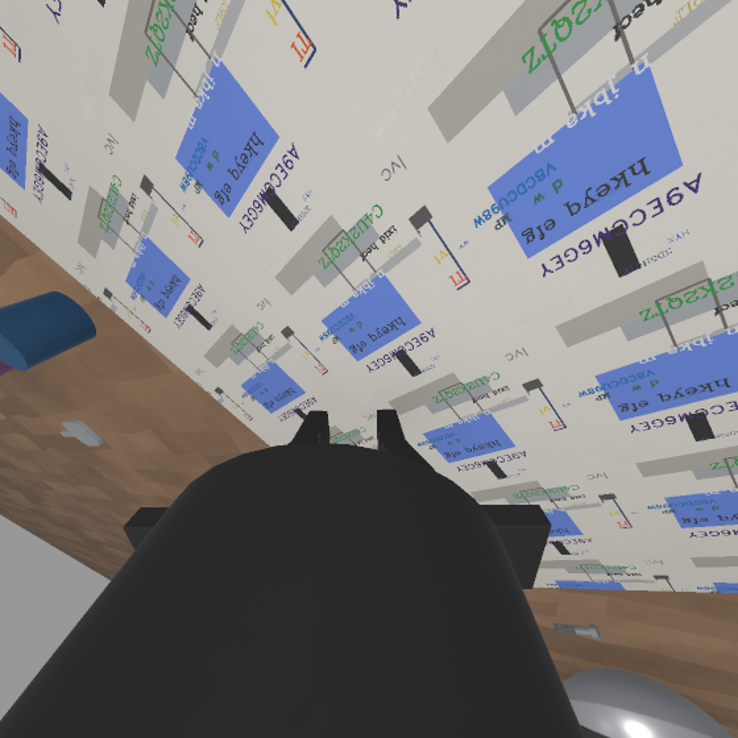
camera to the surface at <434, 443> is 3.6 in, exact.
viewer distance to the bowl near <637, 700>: 5.1 in
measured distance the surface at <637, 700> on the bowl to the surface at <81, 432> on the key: 12.5 in
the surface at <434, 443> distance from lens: 3.6 in
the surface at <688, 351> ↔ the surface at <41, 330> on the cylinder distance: 6.9 in
